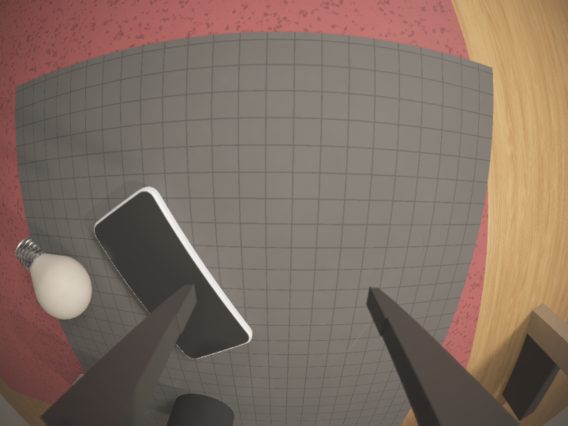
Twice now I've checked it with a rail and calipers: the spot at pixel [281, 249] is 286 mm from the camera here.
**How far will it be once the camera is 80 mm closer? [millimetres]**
206 mm

